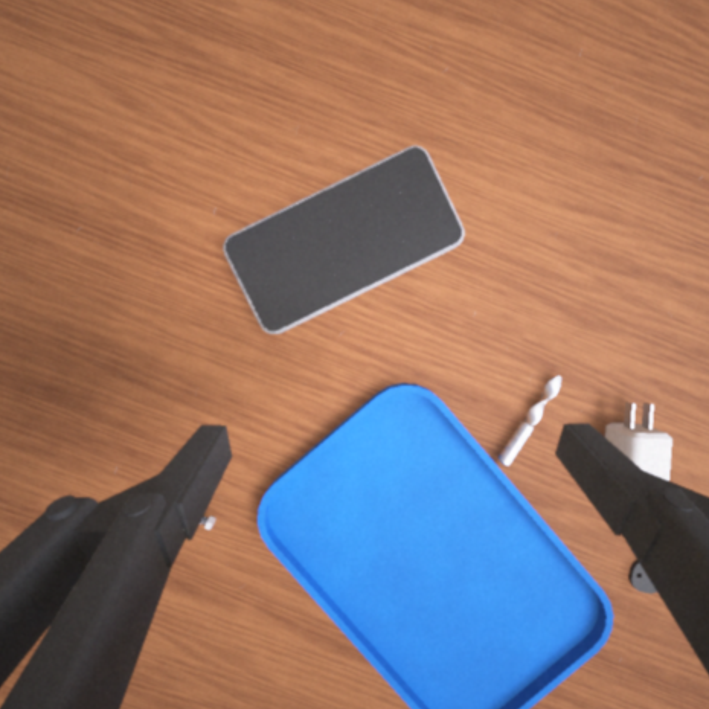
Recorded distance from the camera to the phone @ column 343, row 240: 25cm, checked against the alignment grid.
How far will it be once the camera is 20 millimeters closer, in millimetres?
230

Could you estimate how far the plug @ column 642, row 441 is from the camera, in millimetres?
239

